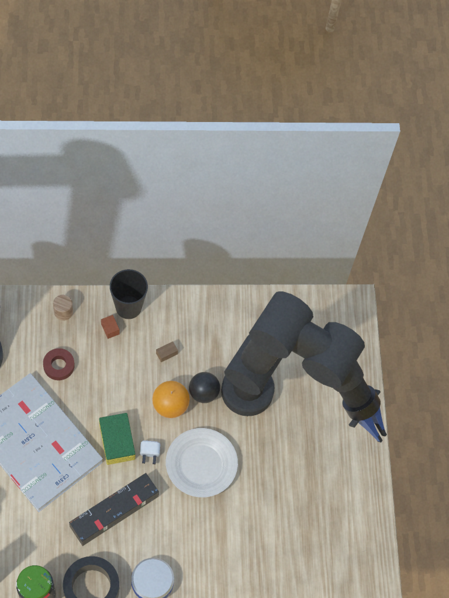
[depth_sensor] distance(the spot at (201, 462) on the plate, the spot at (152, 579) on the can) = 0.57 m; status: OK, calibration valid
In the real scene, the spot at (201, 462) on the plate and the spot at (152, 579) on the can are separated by 0.57 m, point to point.
